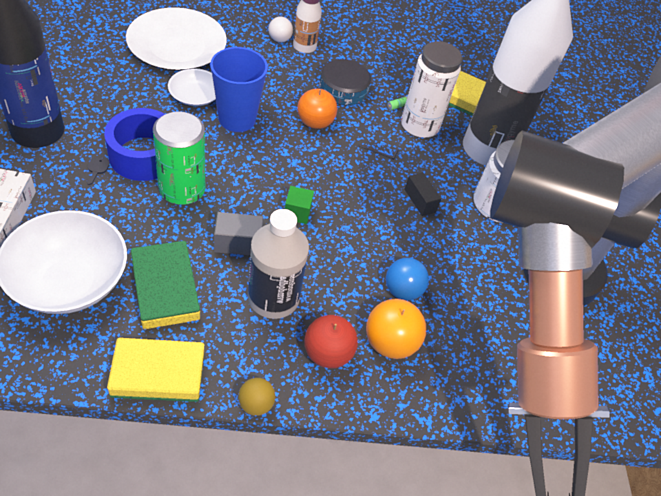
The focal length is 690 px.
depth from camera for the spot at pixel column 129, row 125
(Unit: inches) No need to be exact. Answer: around 40 in
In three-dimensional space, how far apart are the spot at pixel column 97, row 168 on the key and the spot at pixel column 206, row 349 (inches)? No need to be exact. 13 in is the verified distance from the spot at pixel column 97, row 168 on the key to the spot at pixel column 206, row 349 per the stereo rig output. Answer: 13 in
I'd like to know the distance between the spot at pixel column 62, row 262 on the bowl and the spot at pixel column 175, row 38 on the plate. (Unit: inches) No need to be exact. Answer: around 19 in
